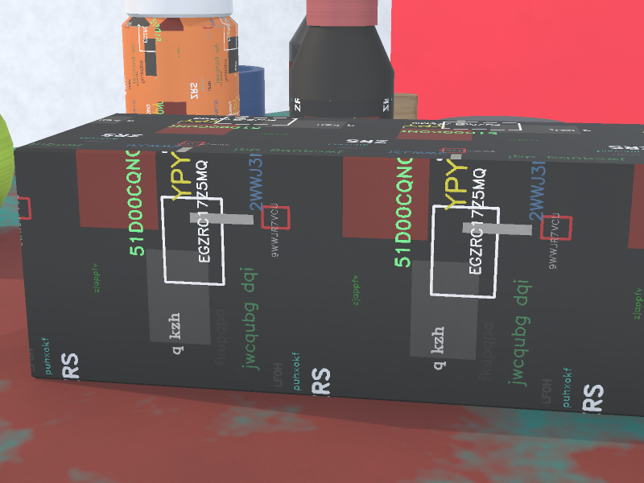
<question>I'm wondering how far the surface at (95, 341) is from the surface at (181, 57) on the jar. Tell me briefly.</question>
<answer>I'd say 33.5 cm.</answer>
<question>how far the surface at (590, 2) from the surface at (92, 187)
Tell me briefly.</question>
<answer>Around 68.6 cm, point to point.</answer>
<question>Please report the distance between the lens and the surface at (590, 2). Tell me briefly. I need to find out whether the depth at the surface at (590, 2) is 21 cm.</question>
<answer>Its depth is about 84.9 cm.</answer>
